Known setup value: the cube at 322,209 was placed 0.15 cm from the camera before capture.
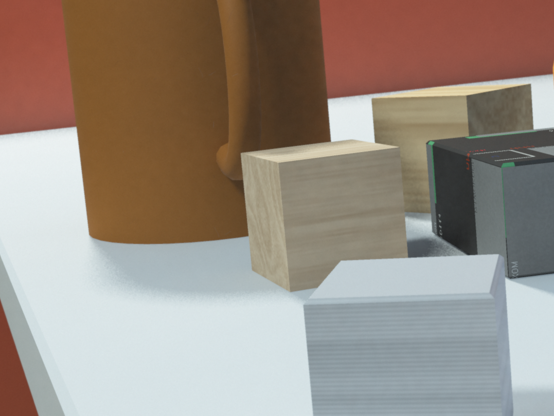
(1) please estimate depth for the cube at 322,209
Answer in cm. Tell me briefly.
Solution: About 30.1 cm, going by the photo. Is 0.15 cm a typo?
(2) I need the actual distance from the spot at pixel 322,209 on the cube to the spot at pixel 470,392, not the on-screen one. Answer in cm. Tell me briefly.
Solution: It's about 13.7 cm.
